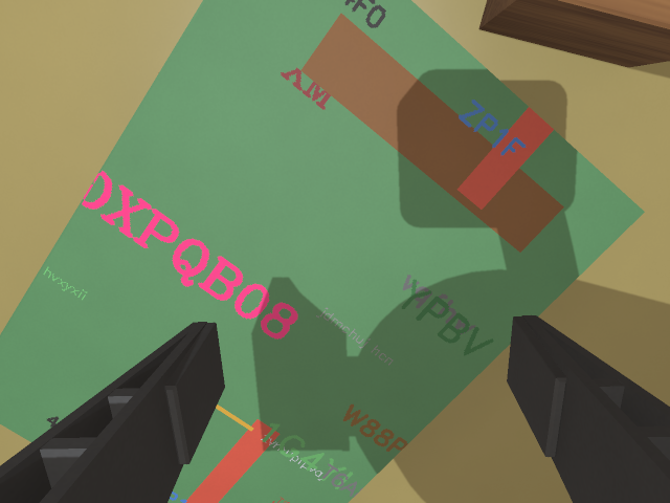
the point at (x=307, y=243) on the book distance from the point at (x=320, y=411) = 6.5cm
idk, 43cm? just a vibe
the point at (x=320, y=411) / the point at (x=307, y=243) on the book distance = 6.5cm
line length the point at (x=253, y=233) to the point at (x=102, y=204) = 5cm
